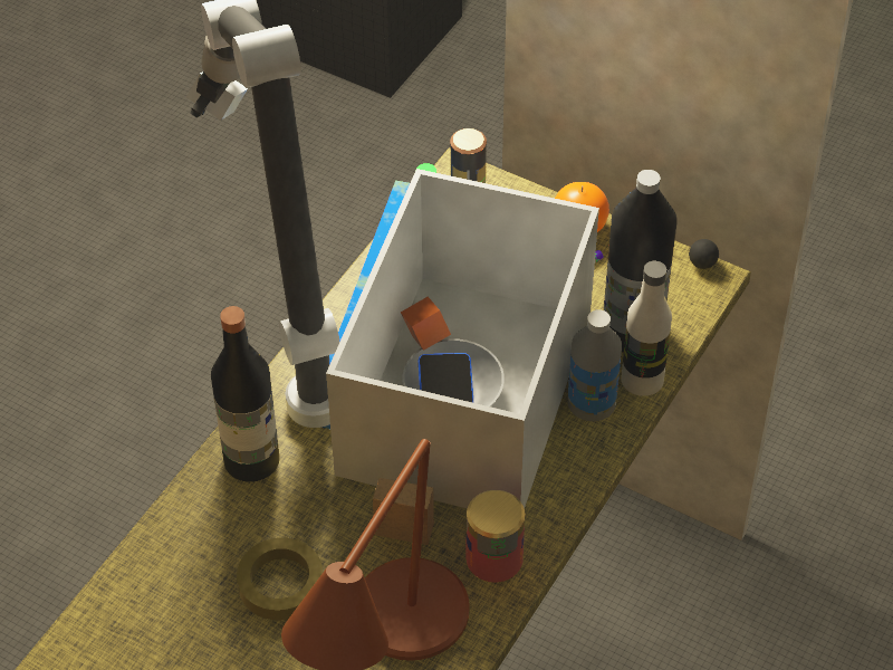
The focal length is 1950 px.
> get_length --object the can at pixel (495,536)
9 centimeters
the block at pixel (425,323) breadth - 4 centimeters.
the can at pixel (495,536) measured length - 9 centimeters.
